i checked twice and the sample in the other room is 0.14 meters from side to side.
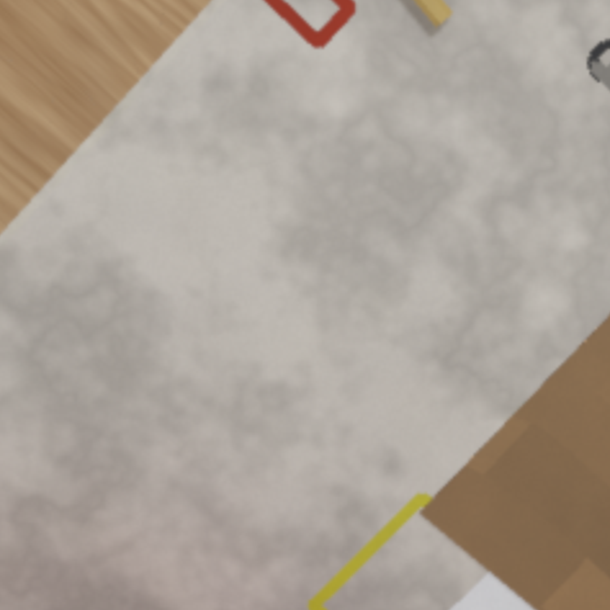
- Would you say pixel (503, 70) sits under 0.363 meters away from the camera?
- yes
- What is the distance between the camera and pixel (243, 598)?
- 0.302 meters
